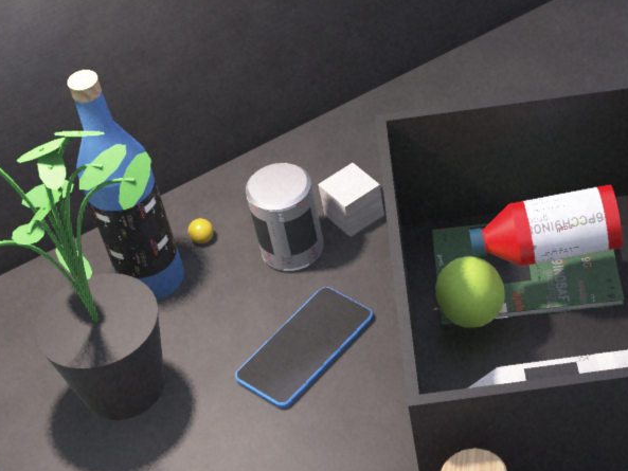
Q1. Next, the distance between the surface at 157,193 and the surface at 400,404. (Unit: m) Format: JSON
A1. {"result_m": 0.36}

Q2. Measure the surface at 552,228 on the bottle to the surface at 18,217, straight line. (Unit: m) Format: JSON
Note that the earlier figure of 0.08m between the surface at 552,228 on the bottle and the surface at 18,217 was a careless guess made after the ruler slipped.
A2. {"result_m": 0.63}

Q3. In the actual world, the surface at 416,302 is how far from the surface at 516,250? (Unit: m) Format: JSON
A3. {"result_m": 0.16}

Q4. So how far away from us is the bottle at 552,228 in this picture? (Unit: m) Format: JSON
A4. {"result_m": 1.46}

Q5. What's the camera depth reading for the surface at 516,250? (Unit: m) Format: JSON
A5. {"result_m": 1.47}

